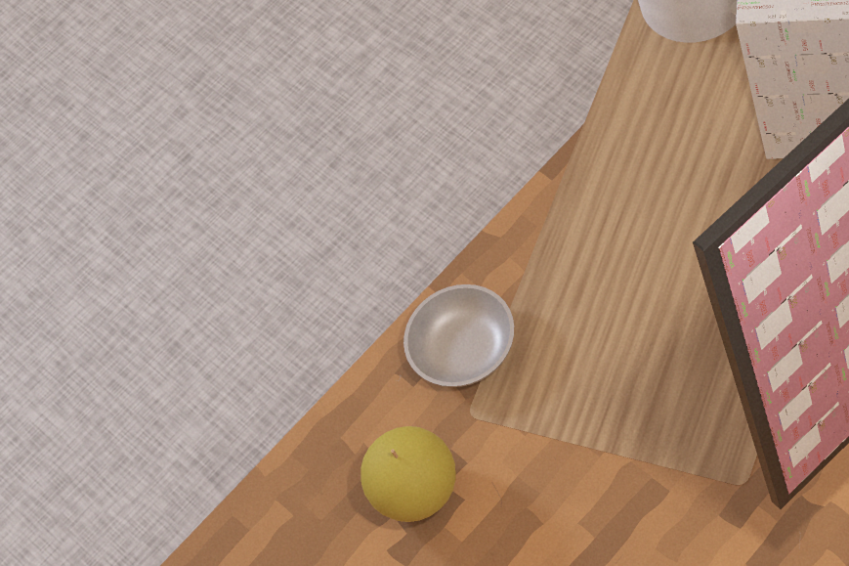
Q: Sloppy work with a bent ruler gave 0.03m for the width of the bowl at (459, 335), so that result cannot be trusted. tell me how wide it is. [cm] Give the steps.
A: Distance from the camera ≈ 151.1 cm
Edges: (404, 335), (513, 335)
Size in pixels = 513 − 404 = 109 px
Focal length ≈ 2060 px
True size = distance from the camera × size in pixels ÷ focal length = 151.1 × 109 ÷ 2060 = 8.0 cm
